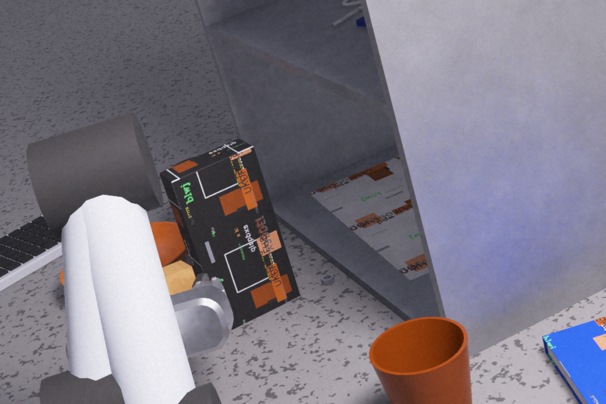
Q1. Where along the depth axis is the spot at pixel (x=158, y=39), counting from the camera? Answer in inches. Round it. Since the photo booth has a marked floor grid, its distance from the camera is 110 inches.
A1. 110

